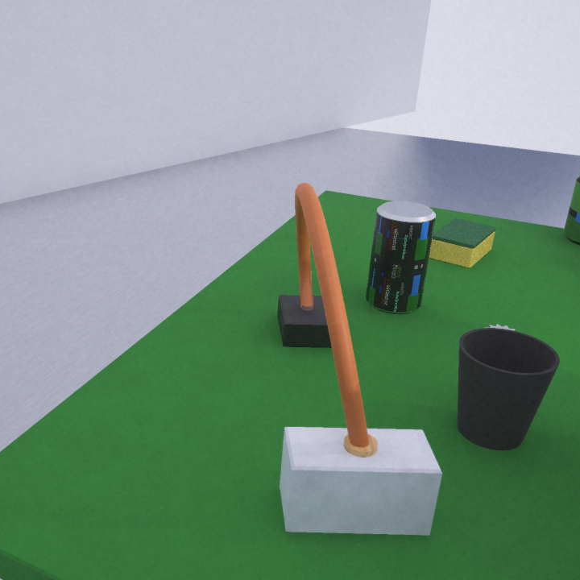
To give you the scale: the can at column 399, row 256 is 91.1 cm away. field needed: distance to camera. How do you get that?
Distance = 91.1 cm (as stated)
No estimate is needed, so the answer is 91.1 cm.
